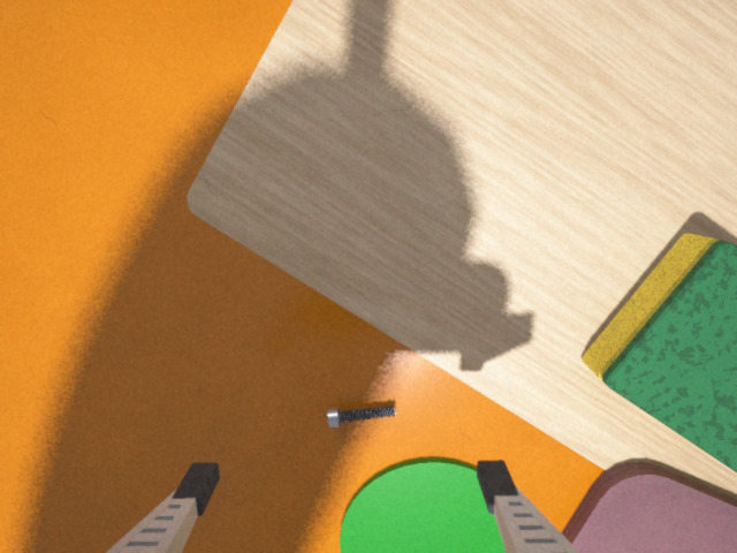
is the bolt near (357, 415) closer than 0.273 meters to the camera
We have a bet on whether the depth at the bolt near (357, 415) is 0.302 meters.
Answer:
Yes
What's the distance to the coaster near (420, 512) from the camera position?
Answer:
0.245 meters
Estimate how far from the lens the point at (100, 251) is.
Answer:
0.223 meters
